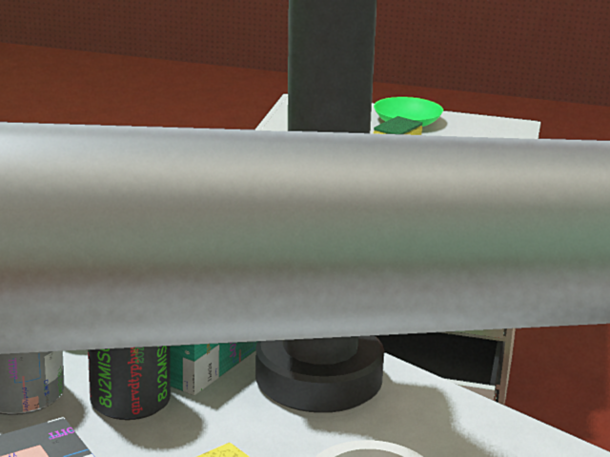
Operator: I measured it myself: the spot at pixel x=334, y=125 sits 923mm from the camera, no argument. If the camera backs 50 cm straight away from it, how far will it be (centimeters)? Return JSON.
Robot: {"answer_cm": 142.3}
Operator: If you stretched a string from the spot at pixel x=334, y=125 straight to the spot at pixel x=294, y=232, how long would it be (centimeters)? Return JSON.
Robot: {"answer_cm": 52.8}
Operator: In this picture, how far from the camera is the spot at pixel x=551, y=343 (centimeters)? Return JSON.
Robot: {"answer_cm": 272.9}
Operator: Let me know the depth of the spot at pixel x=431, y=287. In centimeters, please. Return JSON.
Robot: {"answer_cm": 43}
